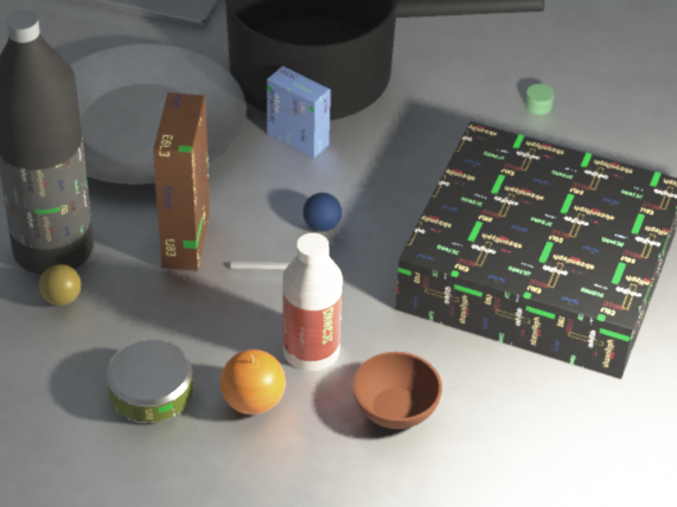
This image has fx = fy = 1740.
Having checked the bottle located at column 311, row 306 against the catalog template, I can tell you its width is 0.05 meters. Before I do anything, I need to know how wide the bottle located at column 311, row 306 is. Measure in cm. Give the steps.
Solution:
Actual span = 5.0 cm (given)
No estimate is needed, so the answer is 5.0 cm.
